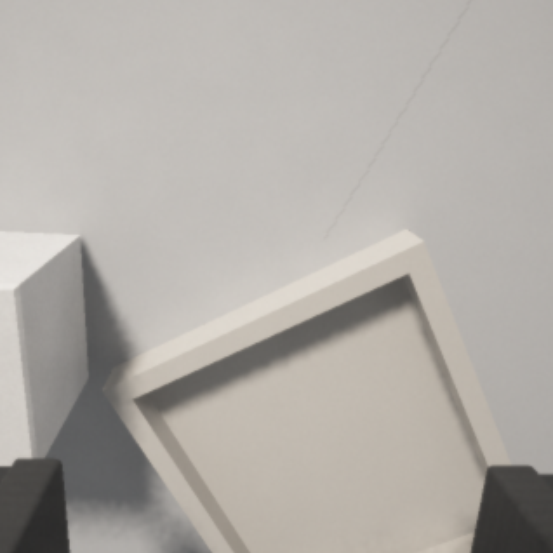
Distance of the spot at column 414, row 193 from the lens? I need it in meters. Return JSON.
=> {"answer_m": 0.13}
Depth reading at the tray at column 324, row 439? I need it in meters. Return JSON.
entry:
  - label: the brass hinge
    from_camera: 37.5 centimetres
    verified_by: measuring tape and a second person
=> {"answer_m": 0.147}
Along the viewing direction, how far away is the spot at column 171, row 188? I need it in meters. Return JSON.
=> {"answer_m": 0.125}
